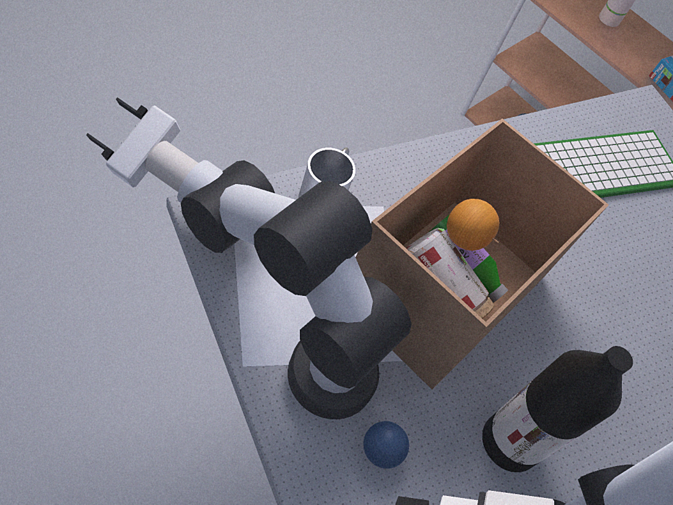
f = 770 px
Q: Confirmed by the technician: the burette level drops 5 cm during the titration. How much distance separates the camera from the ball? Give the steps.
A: Physical span: about 6.1 cm
Endpoints: (363, 444), (409, 444)
Apparent span = 409 - 363 = 46 px
Distance = focal length * physical span / apparent span = 770 * 6.1 / 46 = 102.1 cm
